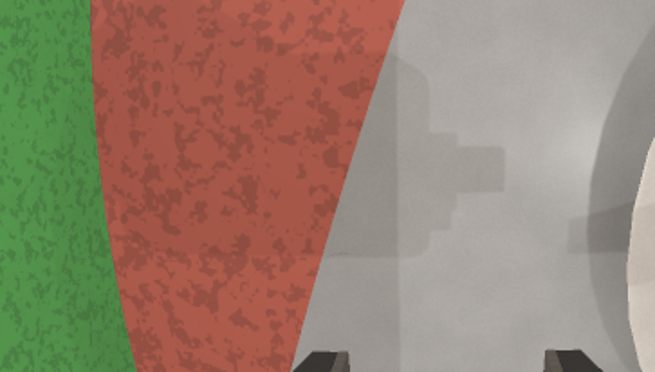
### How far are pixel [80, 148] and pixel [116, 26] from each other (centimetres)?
36.6

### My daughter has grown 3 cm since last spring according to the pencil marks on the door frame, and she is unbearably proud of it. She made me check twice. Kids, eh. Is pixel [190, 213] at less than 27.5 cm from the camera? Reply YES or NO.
YES

